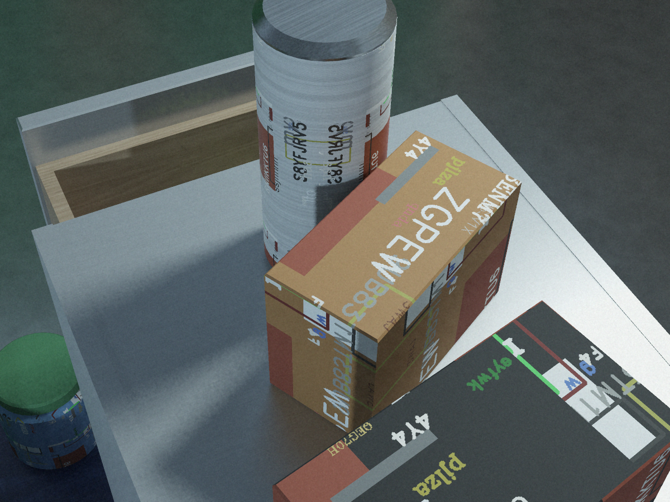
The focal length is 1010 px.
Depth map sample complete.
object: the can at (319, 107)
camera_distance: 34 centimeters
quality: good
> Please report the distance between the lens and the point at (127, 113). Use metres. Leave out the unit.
0.518
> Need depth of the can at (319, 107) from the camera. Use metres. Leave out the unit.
0.34
